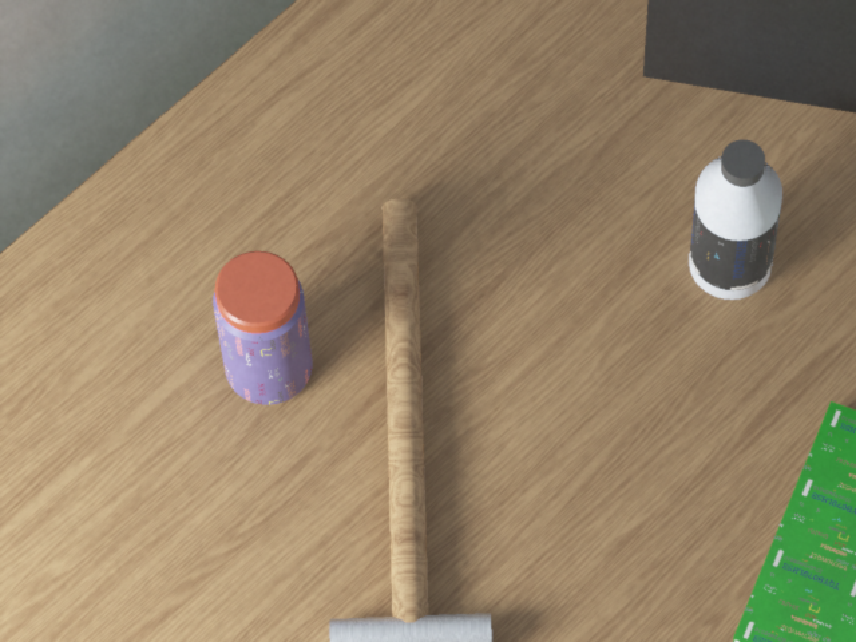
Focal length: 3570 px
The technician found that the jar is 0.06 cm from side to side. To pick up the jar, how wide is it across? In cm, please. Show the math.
0.06 cm can't be right, so I'll go by the picture.
Distance: about 243.9 cm
Edges: (219, 333), (306, 321)
Size in the image = sqrt((306 - 219)^2 + (333 - 321)^2) = 88 px
Actual size = distance * size in the image / focal length = 243.9 * 88 / 3570 = 6.0 cm
